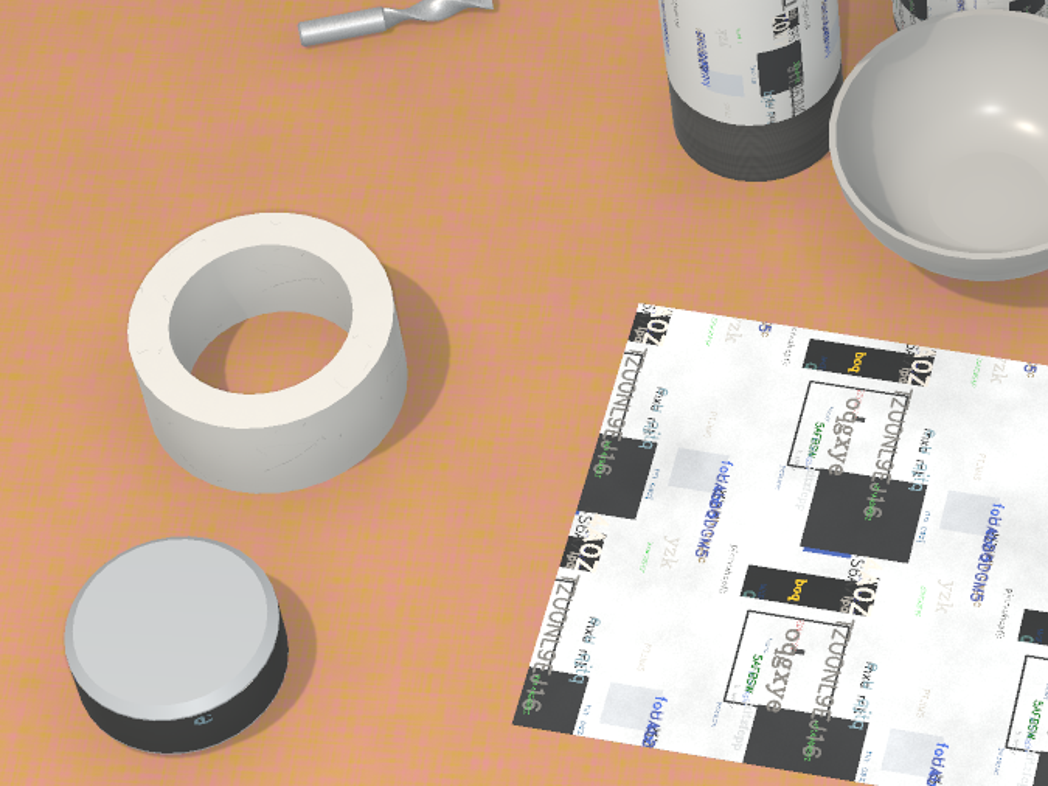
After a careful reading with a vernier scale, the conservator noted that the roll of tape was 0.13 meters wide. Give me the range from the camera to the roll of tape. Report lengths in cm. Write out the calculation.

Real size ≈ 13.0 cm, as given
Edge pixels: (141, 391), (397, 314)
Size in the image = √((397 − 141)² + (391 − 314)²) = 267 px
Focal length ≈ 4410 px
Distance from the camera = focal length × real size / size in the image = 4410 × 13.0 / 267 = 214.7 cm
